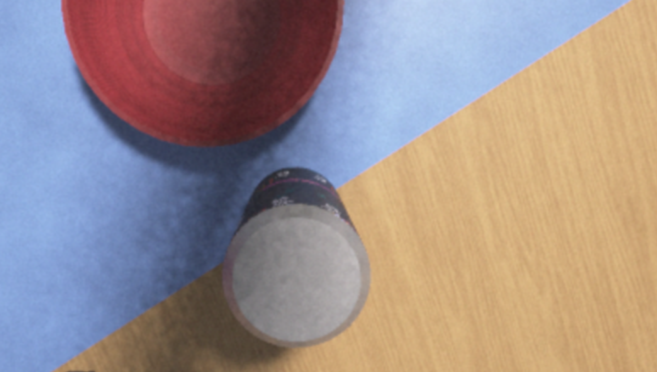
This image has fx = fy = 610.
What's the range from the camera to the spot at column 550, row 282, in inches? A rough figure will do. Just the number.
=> 14
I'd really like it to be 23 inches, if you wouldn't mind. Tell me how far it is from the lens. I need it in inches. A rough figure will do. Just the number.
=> 14
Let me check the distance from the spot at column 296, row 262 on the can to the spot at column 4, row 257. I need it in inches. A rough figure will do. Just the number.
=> 9
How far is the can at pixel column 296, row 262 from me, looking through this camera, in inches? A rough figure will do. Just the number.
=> 8
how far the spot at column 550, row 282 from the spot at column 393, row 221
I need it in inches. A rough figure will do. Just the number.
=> 4
